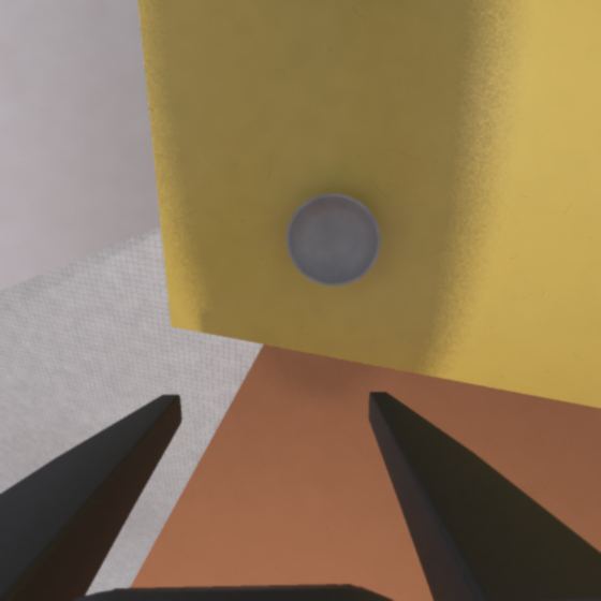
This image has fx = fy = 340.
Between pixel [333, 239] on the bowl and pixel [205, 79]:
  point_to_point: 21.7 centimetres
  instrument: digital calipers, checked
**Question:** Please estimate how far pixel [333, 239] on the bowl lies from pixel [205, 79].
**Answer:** You said it's 21.7 centimetres.

